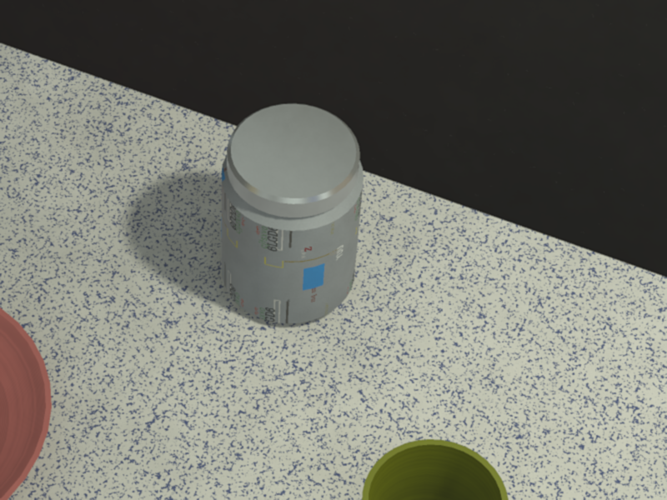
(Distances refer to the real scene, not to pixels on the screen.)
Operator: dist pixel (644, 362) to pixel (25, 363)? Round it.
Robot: 13in
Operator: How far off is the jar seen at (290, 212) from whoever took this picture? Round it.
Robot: 37in
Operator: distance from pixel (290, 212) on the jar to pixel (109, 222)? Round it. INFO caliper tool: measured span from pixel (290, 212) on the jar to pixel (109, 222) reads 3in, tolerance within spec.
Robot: 3in
